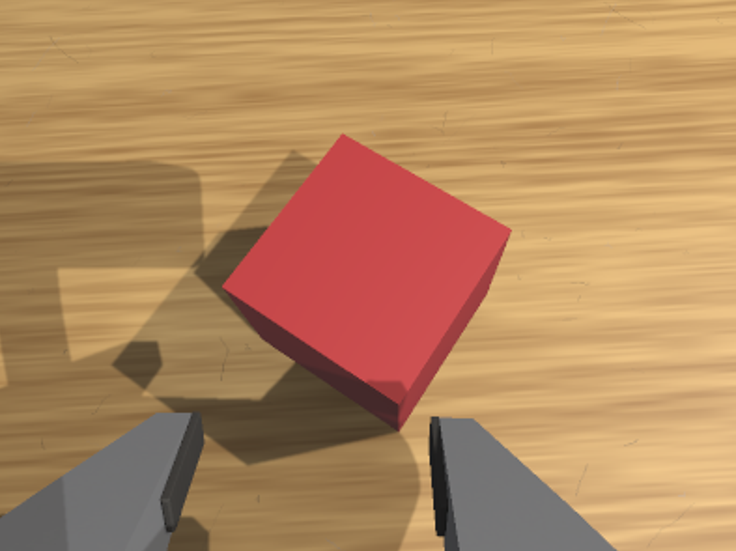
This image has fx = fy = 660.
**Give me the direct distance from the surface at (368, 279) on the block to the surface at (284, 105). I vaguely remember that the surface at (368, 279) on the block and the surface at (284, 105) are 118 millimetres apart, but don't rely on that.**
106 millimetres

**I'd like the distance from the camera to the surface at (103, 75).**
249 millimetres

